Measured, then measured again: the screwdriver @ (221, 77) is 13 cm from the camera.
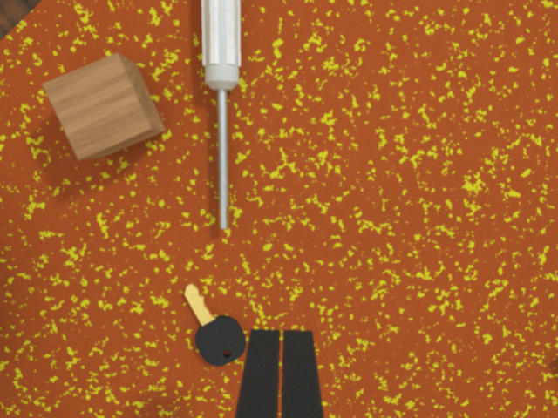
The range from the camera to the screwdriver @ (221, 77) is 13 cm.
